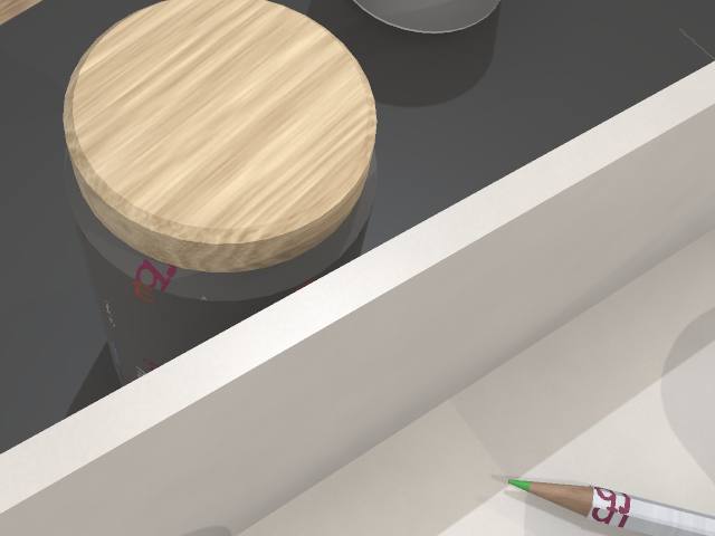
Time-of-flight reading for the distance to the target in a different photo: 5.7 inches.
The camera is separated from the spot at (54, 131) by 12.3 inches.
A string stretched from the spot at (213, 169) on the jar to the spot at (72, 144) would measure 1 inch.
